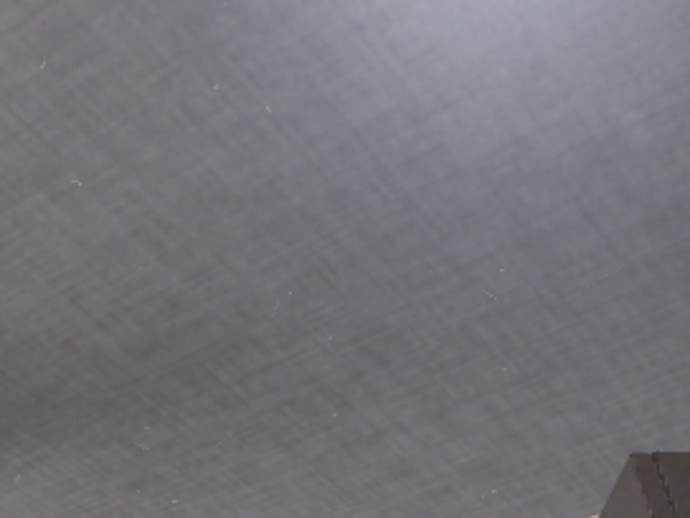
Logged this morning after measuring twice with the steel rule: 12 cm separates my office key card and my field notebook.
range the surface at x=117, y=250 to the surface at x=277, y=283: 6.8 cm
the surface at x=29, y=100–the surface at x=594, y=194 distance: 21.4 cm
